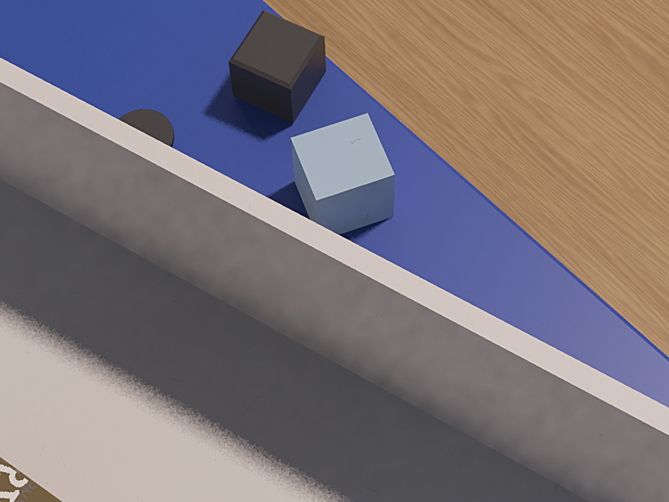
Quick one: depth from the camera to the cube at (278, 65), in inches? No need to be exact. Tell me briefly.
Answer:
The camera is 20 inches from the cube at (278, 65).
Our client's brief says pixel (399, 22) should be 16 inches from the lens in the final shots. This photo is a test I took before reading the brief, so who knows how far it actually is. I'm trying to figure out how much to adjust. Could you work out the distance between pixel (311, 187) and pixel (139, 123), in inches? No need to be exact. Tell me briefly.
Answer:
About 3 inches apart.
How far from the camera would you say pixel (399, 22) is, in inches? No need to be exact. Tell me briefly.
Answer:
66 inches from the camera.
